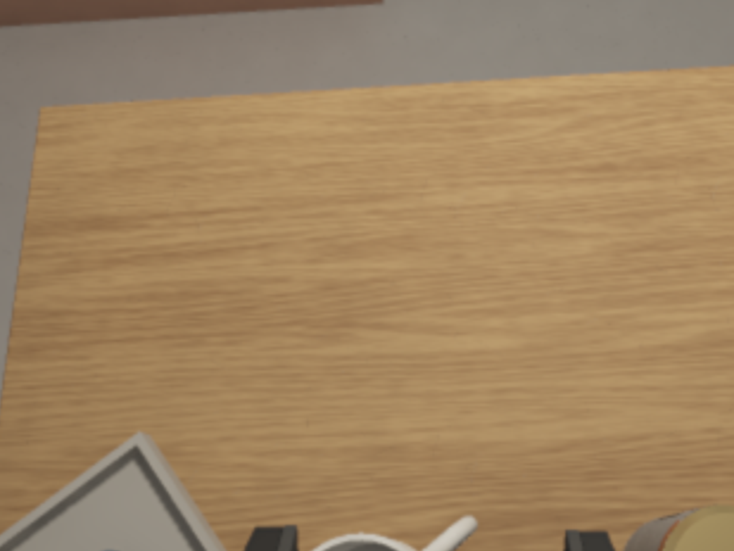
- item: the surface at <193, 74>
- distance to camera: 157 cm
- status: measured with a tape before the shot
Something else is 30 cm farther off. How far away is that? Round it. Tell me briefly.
It works out to 187 cm.

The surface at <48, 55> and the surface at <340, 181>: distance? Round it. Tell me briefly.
It comes to 126 cm.

